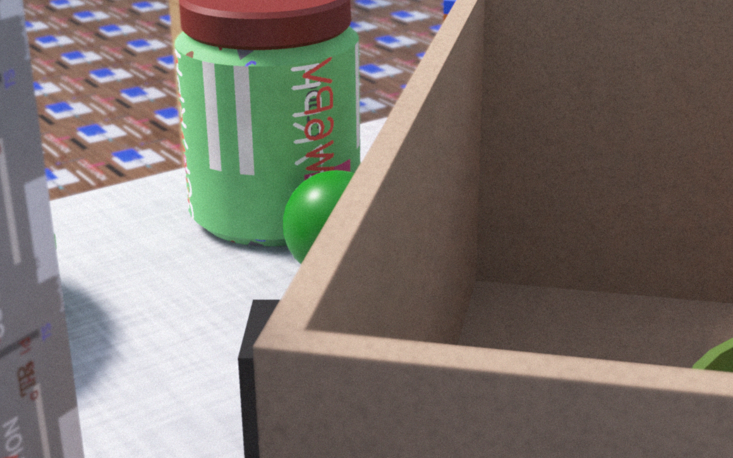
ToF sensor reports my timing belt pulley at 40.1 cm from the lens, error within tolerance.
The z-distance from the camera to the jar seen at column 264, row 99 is 47 cm.
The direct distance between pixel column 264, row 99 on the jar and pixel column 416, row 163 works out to 18.1 cm.
